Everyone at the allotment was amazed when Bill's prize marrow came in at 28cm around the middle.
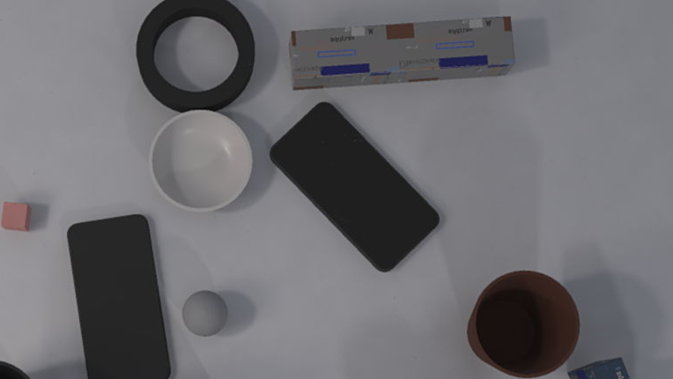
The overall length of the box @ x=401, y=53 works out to 19.5cm.
